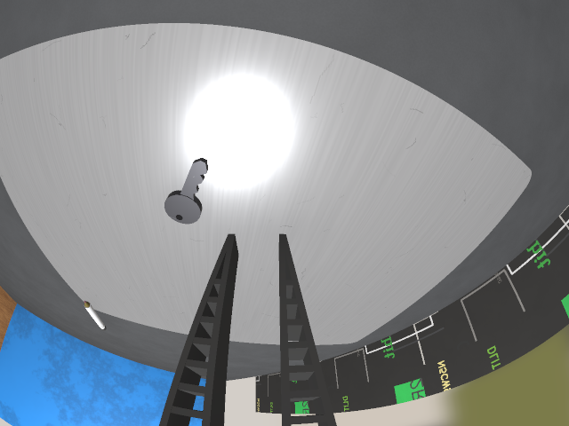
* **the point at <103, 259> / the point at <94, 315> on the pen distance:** 8 inches
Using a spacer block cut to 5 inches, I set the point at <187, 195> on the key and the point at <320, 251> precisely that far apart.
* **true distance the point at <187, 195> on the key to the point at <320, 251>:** 5 inches
